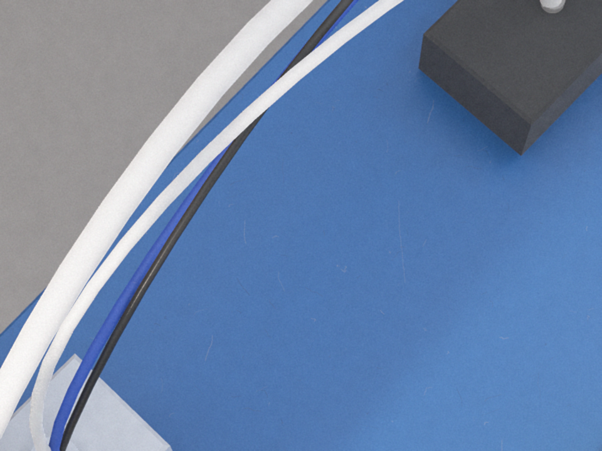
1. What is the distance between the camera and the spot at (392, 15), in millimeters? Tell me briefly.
Around 959mm.
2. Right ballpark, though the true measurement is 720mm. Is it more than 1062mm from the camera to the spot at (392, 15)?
No
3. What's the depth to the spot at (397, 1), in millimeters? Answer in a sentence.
That's 505mm.
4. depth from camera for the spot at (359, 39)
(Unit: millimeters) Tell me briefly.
Depth: 717mm.
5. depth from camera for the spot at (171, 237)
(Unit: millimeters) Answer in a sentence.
The camera is 521mm from the spot at (171, 237).
